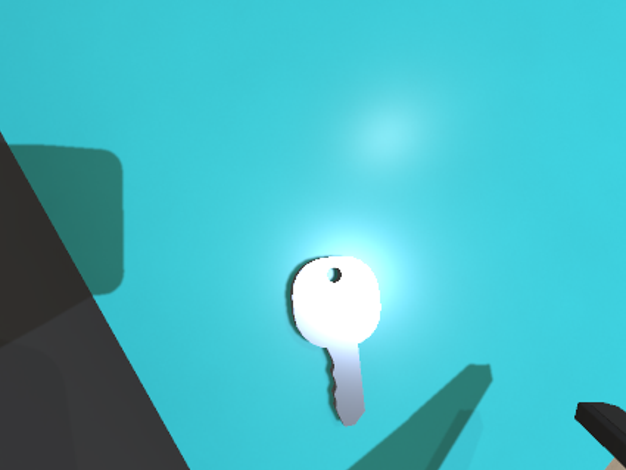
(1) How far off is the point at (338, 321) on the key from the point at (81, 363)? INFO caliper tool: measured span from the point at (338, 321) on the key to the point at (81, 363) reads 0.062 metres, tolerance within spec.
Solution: As the crow flies, the point at (338, 321) on the key to the point at (81, 363) is 0.062 metres.
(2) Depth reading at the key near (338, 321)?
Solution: Measured from the camera, the key near (338, 321) is 0.102 metres away.
